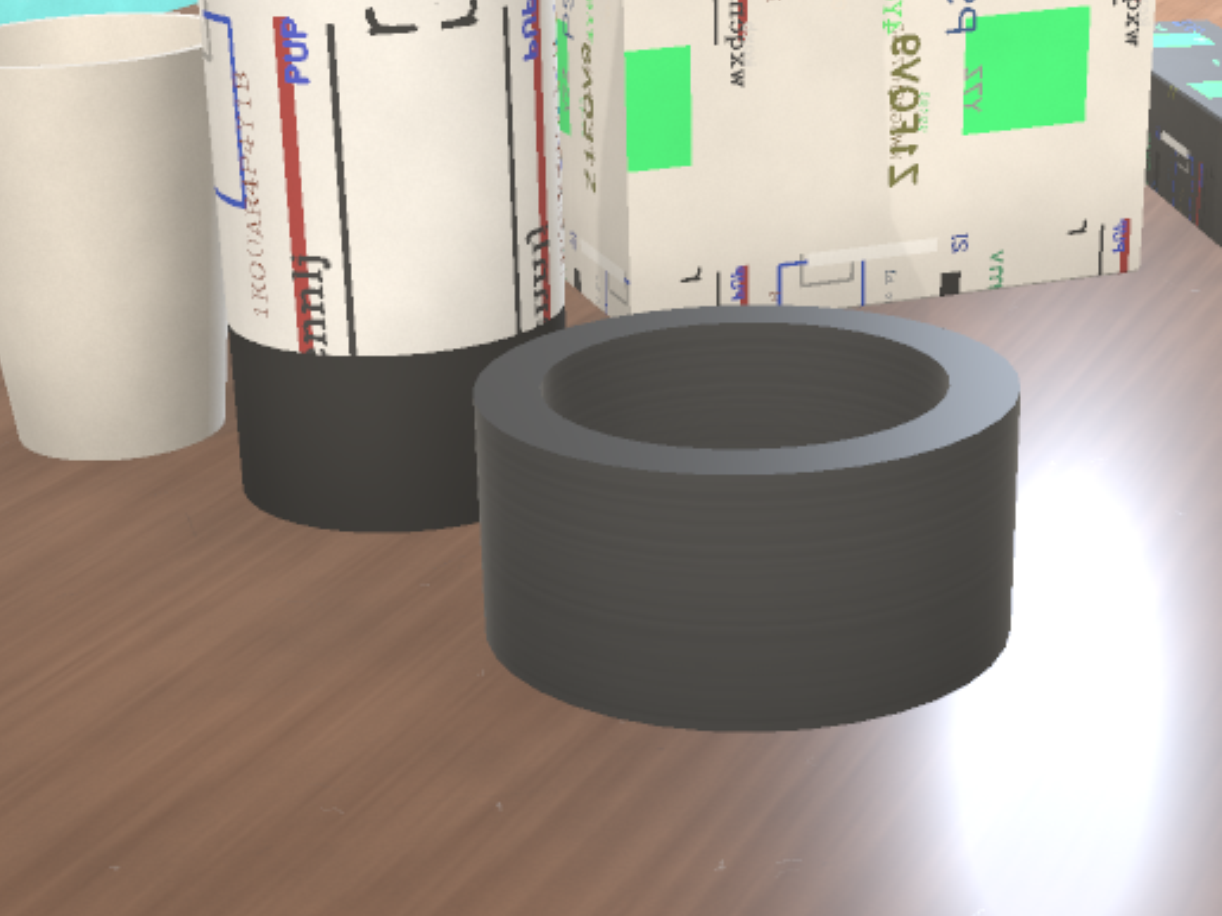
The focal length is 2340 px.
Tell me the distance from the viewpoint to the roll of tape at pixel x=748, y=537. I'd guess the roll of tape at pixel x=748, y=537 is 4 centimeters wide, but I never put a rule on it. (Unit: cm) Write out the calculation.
Actual span ≈ 9.7 cm
Endpoints: (480, 518), (1014, 518)
Span in the image = 1014 - 480 = 534 px
Depth = focal length × actual span / span in the image = 2340 × 9.7 / 534 = 42.5 cm
